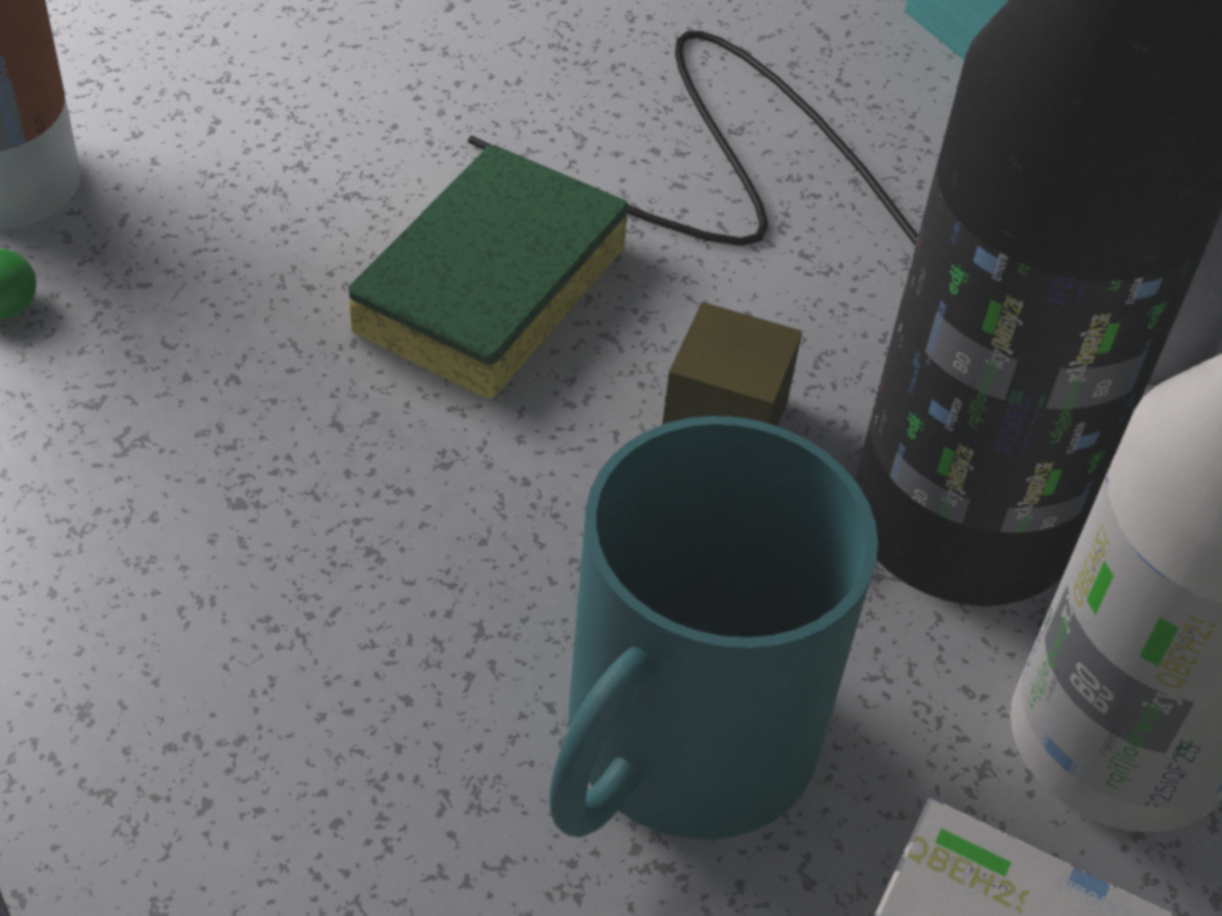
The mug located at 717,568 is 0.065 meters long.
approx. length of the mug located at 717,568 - 0.065 meters
